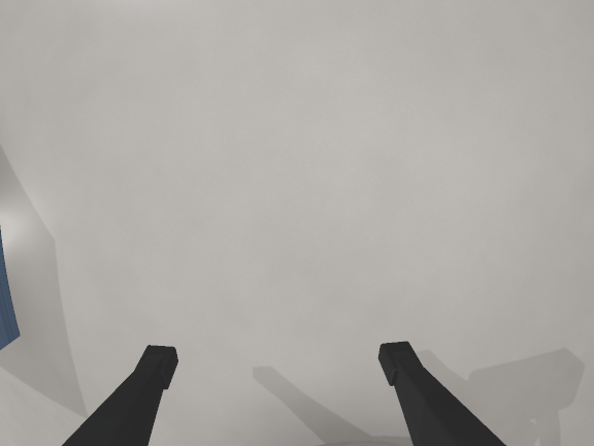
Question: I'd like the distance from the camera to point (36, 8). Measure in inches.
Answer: Approx. 4.4 in.

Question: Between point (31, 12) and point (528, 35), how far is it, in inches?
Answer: Approx. 9.5 in.

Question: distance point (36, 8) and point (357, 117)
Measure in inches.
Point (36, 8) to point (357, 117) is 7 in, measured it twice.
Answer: 7 in.

